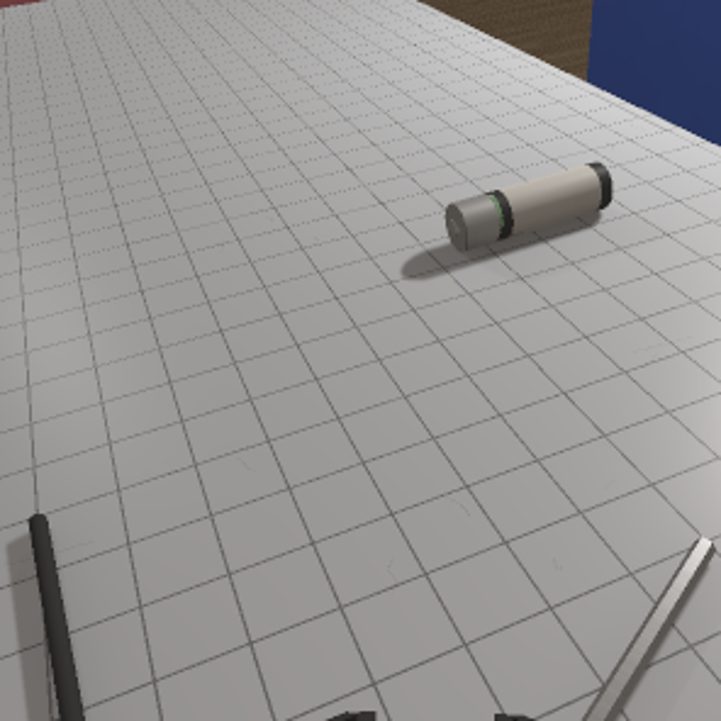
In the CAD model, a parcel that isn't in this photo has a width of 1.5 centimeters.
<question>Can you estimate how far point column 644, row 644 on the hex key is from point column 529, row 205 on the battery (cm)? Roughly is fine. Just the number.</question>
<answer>18</answer>
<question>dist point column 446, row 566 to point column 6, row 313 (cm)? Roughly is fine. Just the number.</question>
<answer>20</answer>
